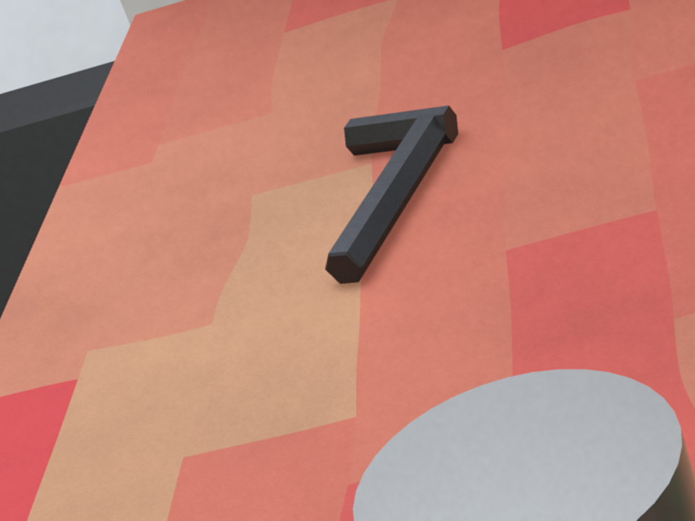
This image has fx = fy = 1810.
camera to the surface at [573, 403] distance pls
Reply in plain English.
About 20.8 centimeters from the camera.
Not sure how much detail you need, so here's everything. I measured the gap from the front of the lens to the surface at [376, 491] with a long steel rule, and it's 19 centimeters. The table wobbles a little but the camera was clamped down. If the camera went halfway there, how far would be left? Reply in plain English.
That comes to 9.5 centimeters.
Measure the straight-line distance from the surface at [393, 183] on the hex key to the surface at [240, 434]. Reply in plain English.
Straight line: 7.9 centimeters.
